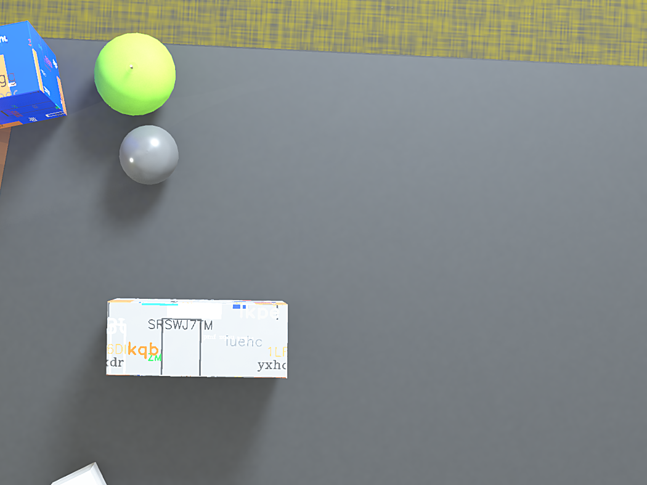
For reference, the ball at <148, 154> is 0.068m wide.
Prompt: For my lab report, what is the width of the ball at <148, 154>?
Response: 0.068m

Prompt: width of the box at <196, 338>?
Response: 0.085m

